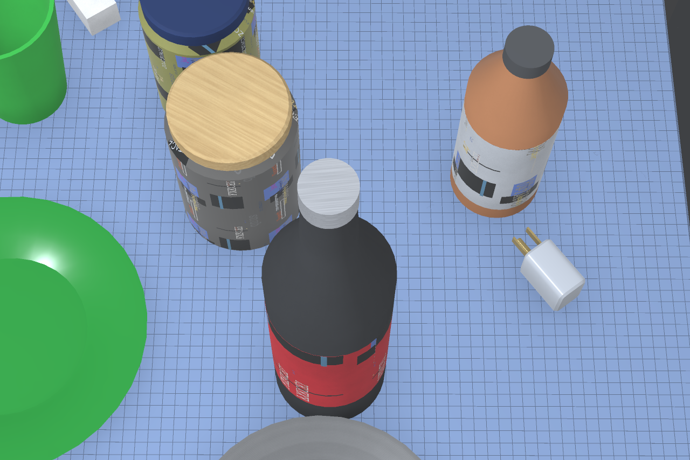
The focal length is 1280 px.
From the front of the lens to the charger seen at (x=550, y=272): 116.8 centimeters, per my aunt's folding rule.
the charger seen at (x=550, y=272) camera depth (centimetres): 116.8
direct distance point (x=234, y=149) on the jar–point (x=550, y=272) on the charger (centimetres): 31.8
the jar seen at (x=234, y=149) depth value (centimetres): 105.1
